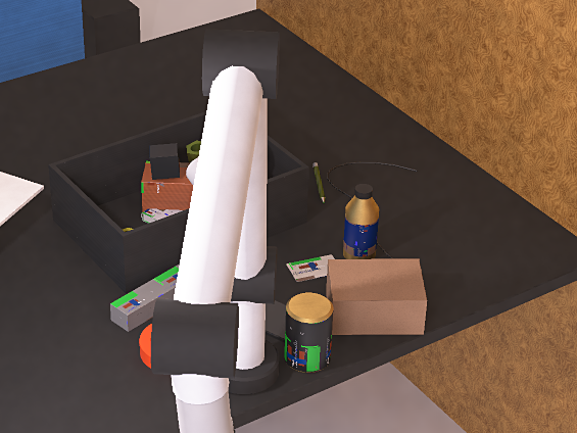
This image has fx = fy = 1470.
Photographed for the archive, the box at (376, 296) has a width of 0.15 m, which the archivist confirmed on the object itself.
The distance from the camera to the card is 2.41 m.
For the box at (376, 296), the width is 0.15 m.
